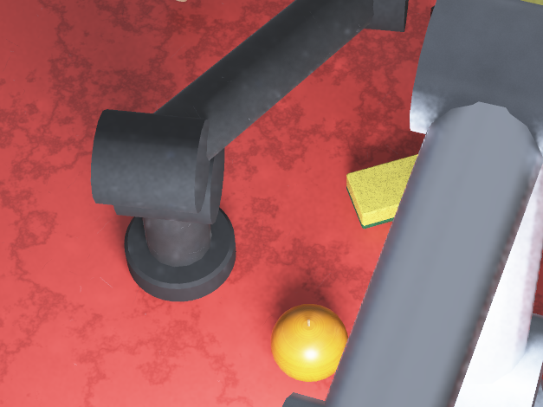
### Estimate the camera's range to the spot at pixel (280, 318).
approx. 1.795 meters

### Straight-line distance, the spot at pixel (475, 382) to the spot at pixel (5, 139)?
approx. 0.643 meters

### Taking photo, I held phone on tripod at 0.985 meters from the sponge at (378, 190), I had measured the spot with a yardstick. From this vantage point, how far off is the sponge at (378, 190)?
0.985 meters

